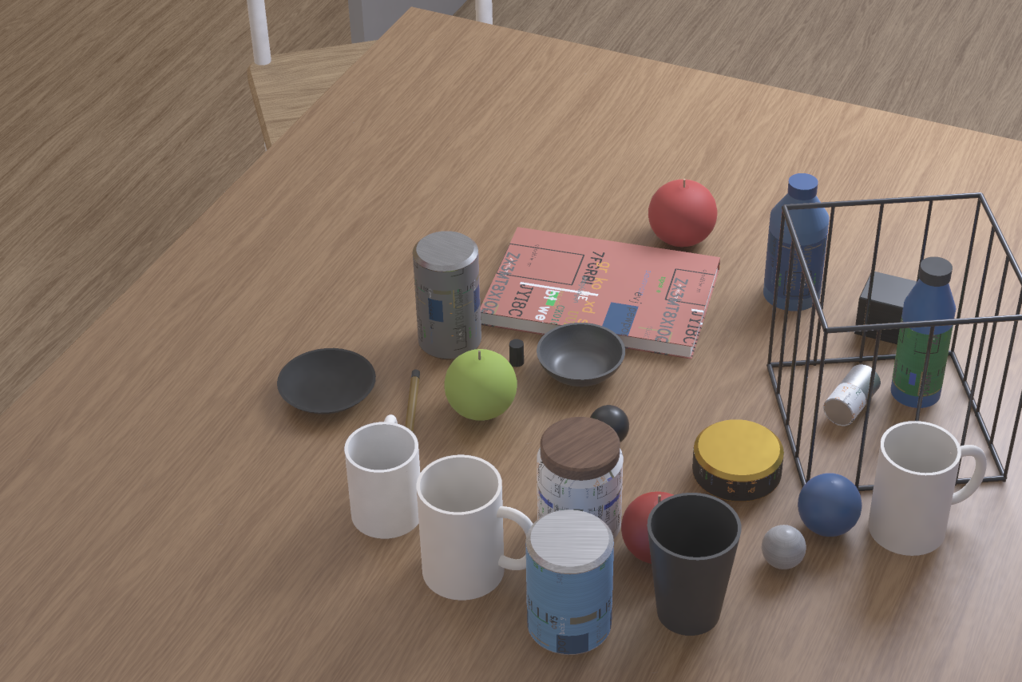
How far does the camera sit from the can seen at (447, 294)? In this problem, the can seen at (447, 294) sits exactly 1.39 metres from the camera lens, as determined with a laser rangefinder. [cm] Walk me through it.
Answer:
Distance = 139.0 cm (your figure)
So the depth is 139.0 cm.
